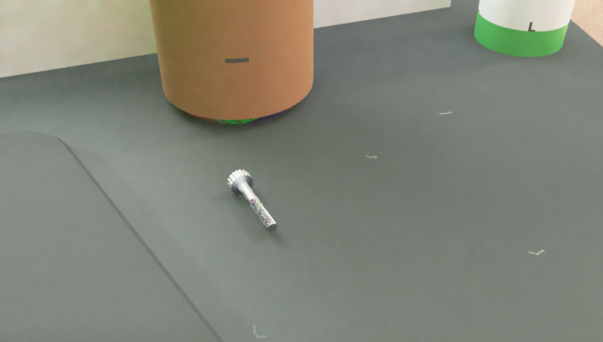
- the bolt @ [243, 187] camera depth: 23 centimeters
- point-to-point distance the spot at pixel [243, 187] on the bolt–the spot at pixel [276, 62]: 6 centimeters
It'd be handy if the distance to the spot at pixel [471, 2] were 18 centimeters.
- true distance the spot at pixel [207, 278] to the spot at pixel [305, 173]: 7 centimeters
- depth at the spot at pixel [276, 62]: 26 centimeters
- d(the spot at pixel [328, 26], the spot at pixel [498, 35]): 10 centimeters
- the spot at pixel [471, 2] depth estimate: 39 centimeters
